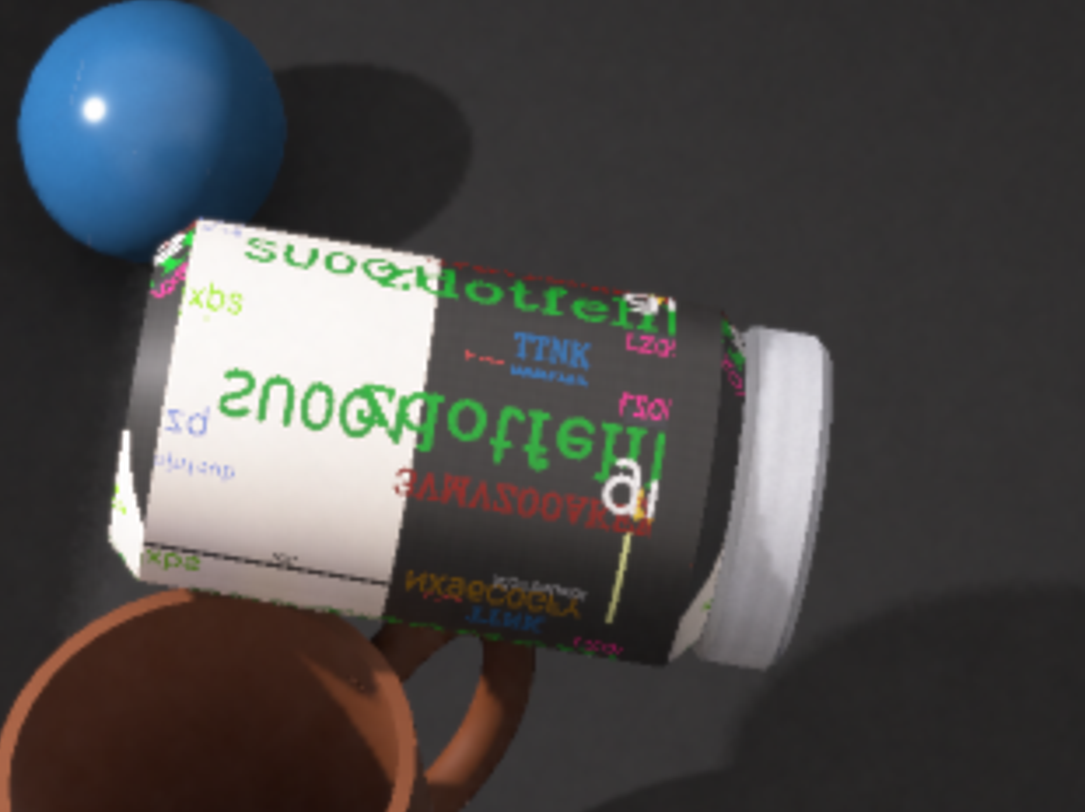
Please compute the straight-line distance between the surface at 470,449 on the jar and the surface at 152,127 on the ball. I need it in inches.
7.3 in.
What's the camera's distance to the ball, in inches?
35.2 in.
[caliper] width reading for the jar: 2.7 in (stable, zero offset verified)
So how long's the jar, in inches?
5.1 in.
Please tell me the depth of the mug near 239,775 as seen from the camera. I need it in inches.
35 in.
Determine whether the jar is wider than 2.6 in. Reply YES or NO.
YES.
